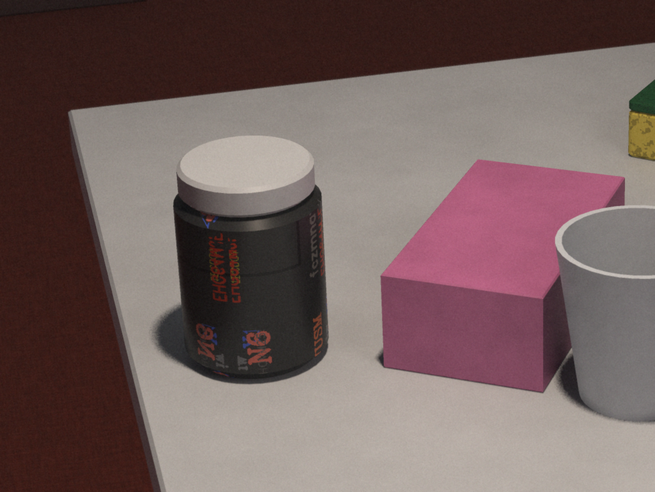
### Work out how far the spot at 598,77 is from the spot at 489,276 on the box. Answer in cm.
About 38.8 cm

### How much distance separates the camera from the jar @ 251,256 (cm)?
About 99.2 cm

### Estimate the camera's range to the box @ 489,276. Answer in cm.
About 100.2 cm

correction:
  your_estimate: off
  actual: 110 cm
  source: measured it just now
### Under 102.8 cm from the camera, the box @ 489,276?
No

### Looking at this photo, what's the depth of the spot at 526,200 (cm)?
About 118.2 cm

